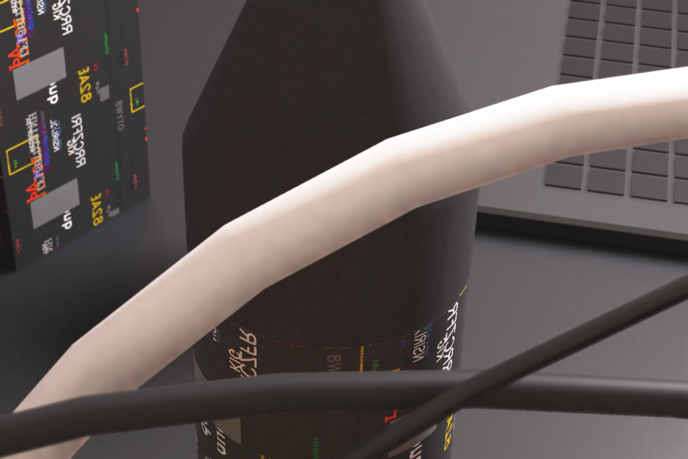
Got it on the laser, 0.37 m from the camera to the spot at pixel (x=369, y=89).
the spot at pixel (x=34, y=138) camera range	0.655 m
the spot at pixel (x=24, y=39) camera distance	0.624 m
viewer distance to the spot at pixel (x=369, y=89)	0.37 m
